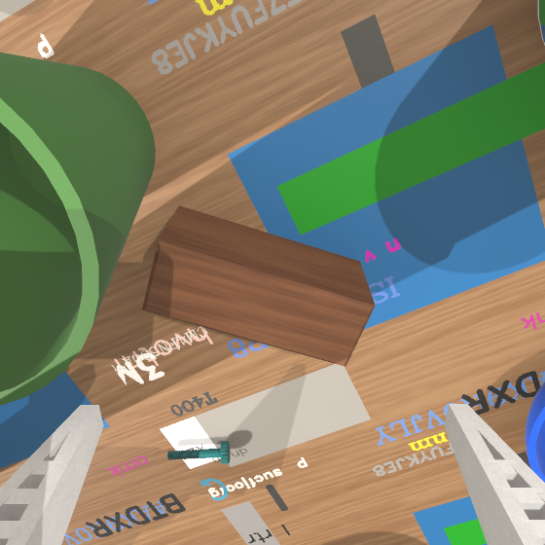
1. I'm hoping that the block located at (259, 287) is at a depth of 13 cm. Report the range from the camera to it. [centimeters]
14.9 cm
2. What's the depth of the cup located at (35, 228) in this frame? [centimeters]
15.7 cm
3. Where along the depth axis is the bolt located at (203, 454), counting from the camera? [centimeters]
22 cm
